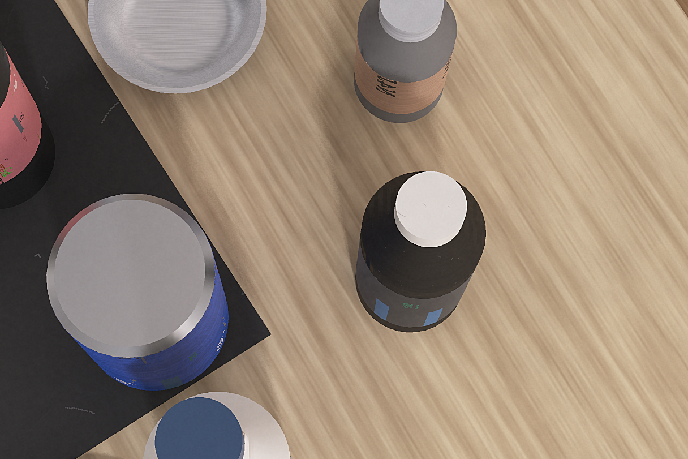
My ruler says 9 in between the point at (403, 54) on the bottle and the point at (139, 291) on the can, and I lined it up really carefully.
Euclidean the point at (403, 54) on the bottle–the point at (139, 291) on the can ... 9 in
